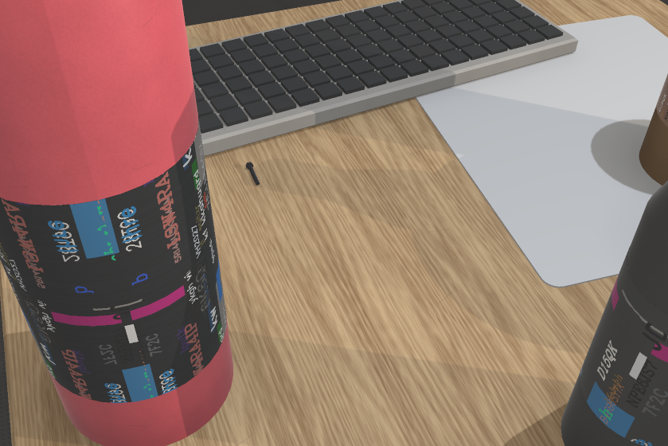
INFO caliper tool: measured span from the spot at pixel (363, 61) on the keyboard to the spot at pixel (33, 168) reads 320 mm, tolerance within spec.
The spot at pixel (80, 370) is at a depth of 256 mm.
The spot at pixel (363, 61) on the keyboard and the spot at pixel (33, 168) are 320 mm apart.
